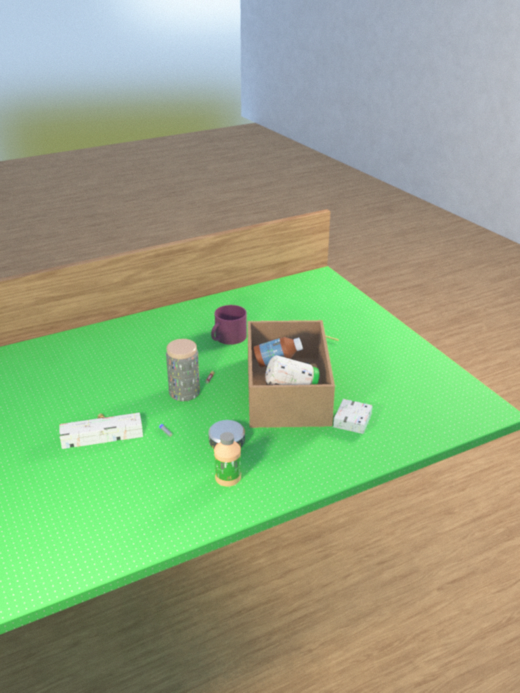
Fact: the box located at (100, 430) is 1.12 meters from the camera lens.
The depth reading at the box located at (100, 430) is 1.12 meters.
